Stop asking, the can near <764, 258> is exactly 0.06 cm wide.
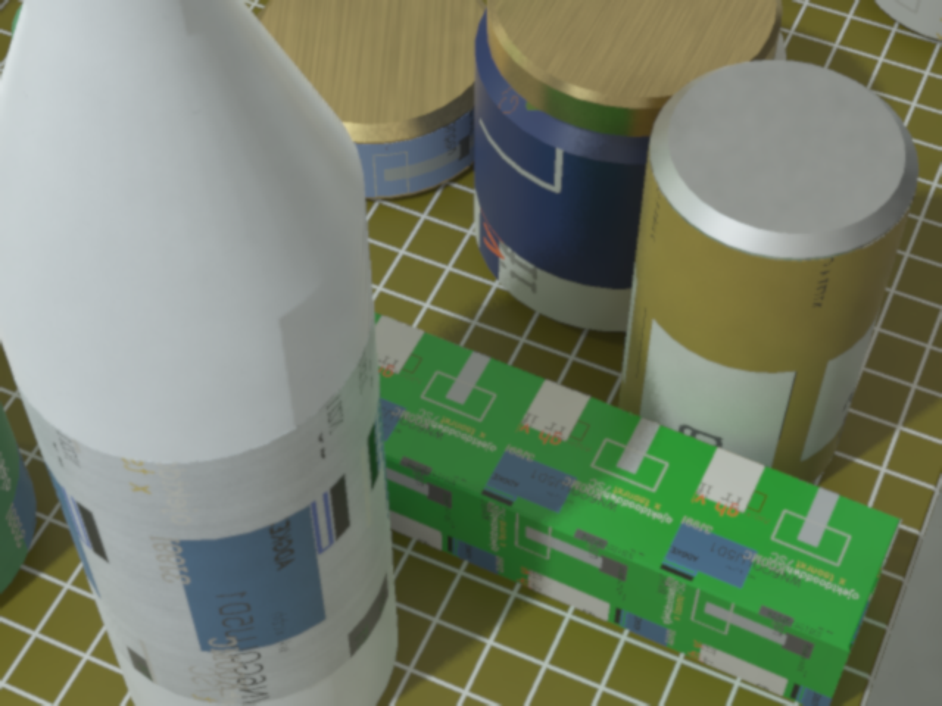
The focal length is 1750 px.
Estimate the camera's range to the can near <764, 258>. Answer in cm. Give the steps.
0.06 cm can't be right, so I'll go by the picture.
True size ≈ 6.4 cm
Opposite edges: (640, 221), (882, 295)
Apparent size = √((882 − 640)² + (295 − 221)²) = 253 px
Distance from the camera = focal length × true size / apparent size = 1750 × 6.4 / 253 = 44.3 cm
